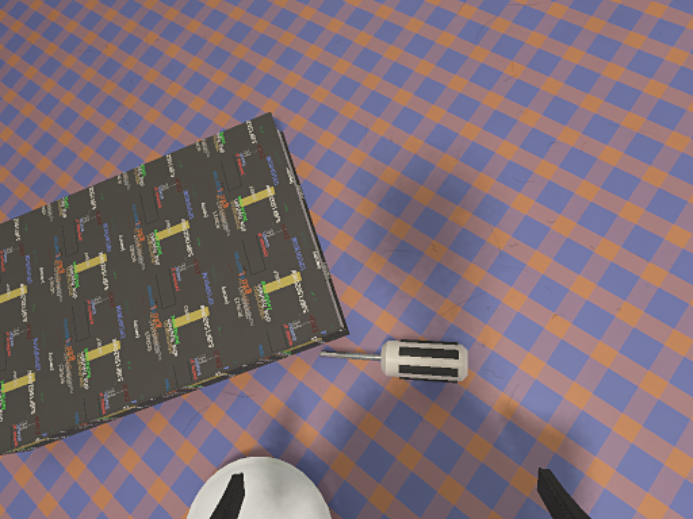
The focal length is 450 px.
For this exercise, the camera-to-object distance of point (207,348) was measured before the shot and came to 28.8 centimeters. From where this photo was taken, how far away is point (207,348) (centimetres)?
28.8 cm

